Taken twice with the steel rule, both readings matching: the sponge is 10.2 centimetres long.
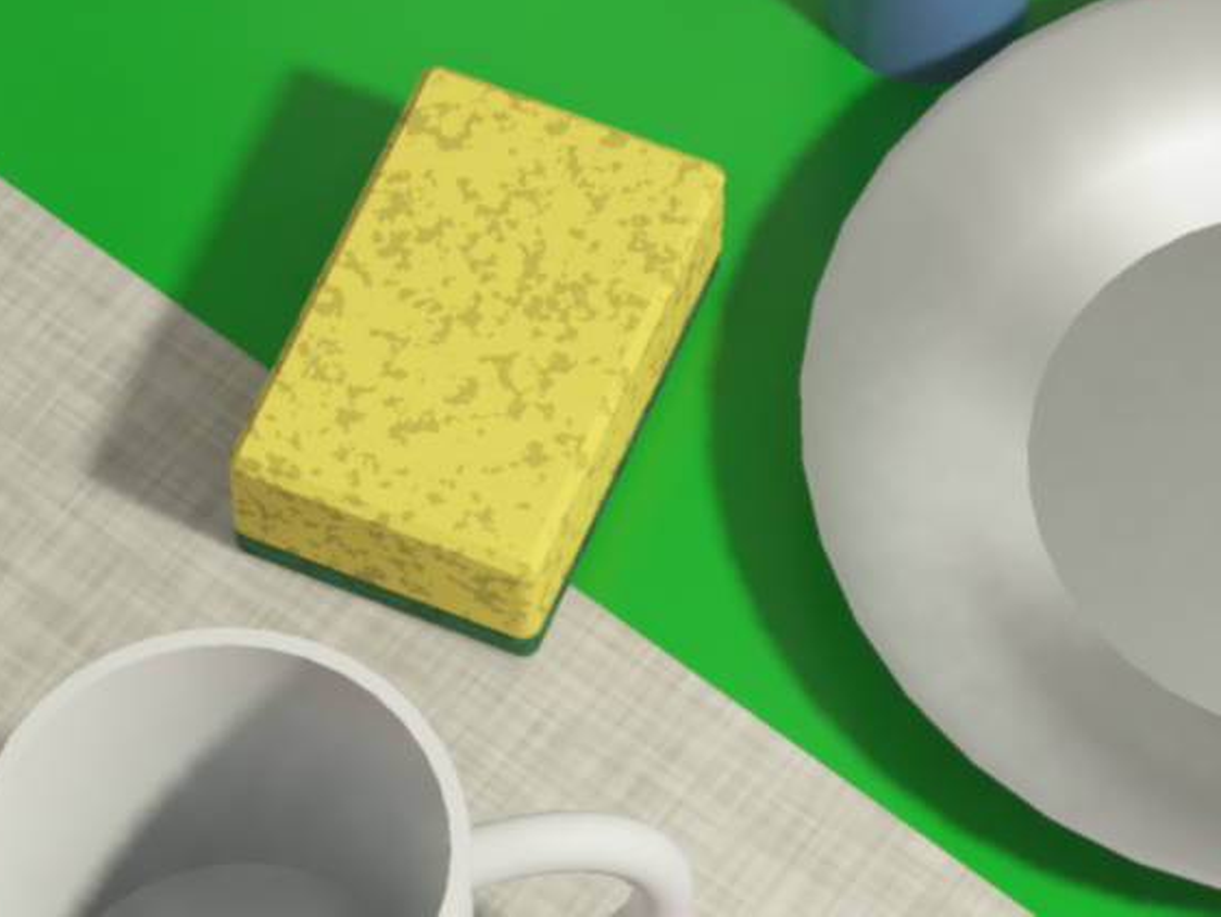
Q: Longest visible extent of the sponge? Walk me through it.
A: Physical size = 10.2 cm (from the question)
There's nothing to calculate: the length is 10.2 cm.
